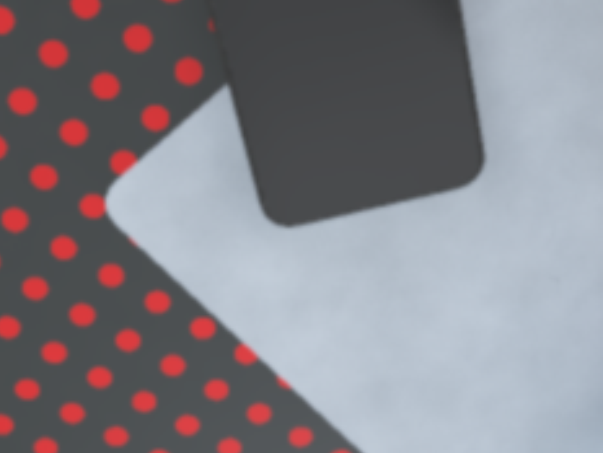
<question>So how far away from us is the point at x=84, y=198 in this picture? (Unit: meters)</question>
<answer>0.404 metres</answer>
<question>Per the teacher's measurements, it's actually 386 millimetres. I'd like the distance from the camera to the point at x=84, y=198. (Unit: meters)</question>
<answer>0.386 metres</answer>
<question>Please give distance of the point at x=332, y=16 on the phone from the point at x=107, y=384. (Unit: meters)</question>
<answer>0.141 metres</answer>
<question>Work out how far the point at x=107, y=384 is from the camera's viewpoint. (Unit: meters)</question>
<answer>0.417 metres</answer>
